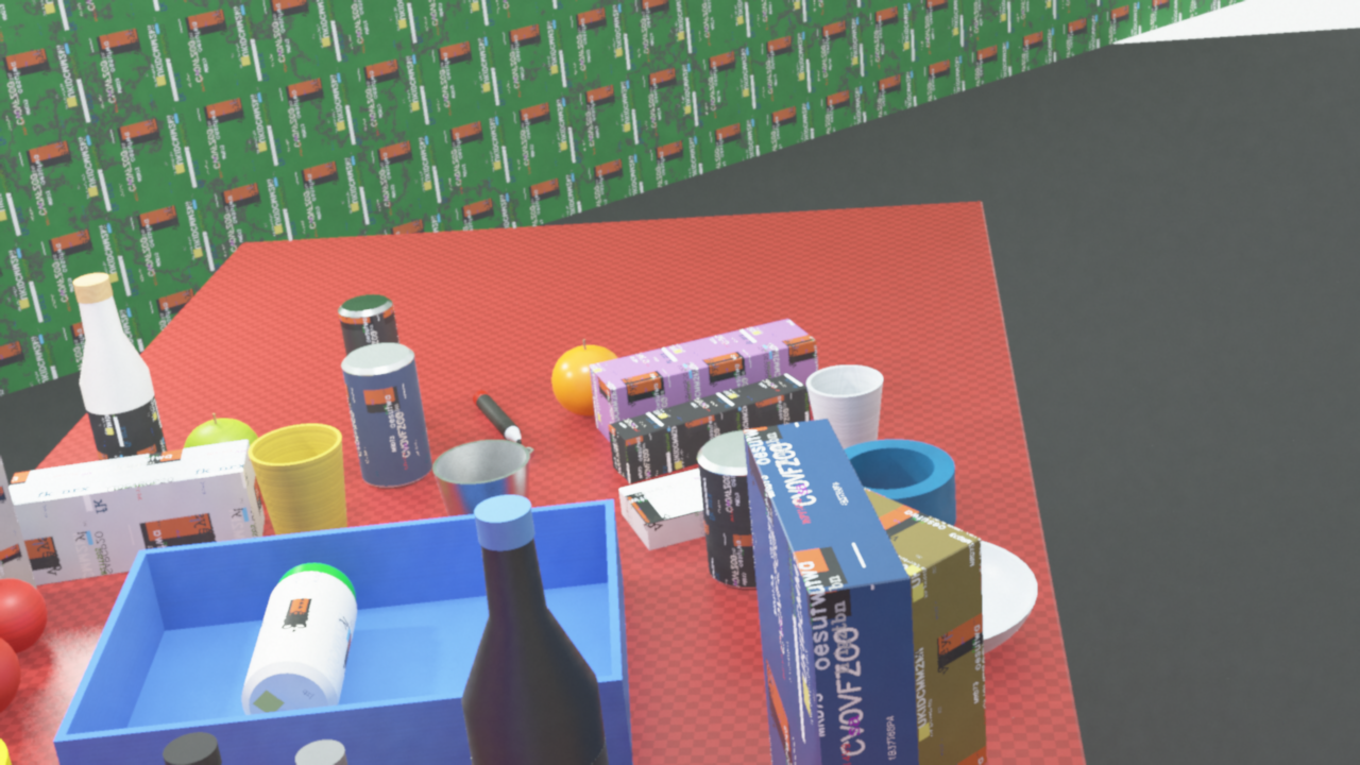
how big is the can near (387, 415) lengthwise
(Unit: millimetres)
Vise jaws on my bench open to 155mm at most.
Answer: Around 133mm
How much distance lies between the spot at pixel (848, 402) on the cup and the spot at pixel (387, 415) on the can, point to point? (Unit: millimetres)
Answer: Around 416mm
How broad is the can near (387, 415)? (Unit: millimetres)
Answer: Around 64mm
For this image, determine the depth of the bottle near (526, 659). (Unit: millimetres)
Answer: Around 954mm
